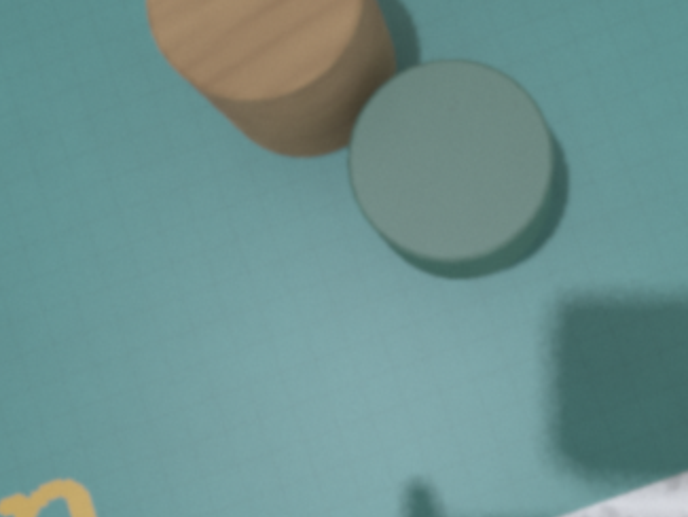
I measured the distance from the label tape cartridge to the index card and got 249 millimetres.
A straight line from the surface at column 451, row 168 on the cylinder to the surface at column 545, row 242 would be 42 millimetres long.
